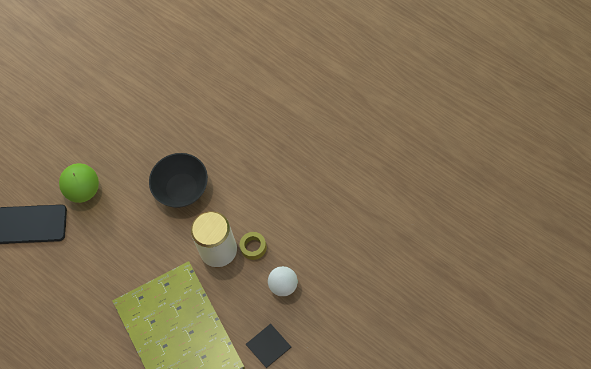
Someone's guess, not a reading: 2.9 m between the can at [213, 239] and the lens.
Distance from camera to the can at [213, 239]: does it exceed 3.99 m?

no

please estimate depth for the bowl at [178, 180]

2.77 m

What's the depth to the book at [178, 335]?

2.62 m

